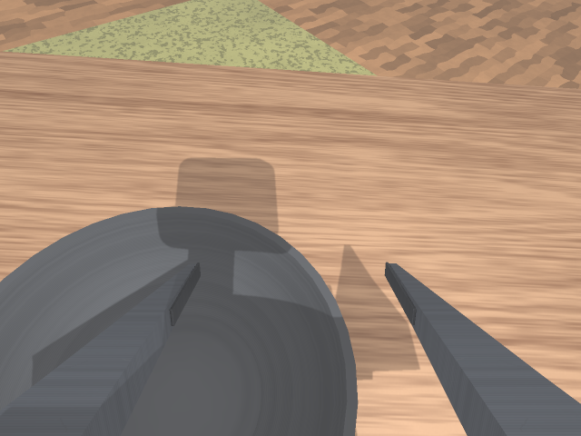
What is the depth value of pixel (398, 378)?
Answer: 14.2 centimeters
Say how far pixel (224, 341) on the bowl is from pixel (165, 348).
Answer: 2.3 centimeters
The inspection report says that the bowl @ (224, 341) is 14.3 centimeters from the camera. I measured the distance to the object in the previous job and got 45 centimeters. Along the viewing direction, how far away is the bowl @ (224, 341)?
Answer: 14.3 centimeters
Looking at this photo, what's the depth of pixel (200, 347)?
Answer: 14.1 centimeters
